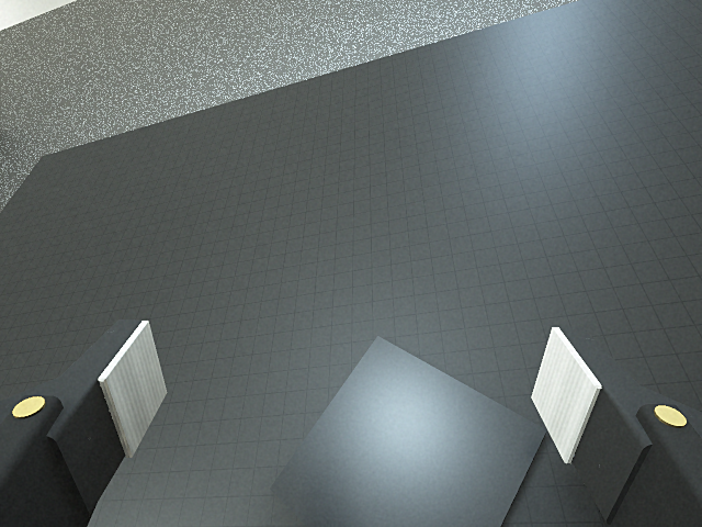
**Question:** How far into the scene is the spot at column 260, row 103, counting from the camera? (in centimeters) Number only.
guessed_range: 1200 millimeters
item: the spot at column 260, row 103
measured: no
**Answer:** 32.5

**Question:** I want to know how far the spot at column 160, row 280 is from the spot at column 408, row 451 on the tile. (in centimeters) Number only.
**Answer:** 16.8

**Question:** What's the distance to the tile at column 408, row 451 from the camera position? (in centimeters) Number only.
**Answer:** 13.9

